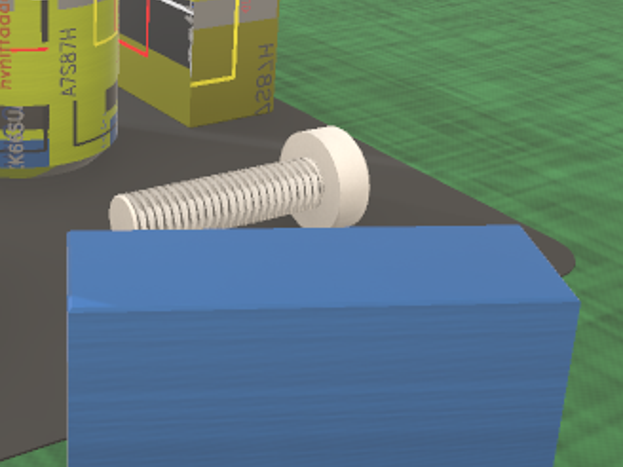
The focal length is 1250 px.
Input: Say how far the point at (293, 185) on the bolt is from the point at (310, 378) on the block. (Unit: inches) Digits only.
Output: 5.1
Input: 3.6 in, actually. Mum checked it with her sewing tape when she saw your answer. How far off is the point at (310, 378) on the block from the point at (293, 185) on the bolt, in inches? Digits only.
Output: 3.6
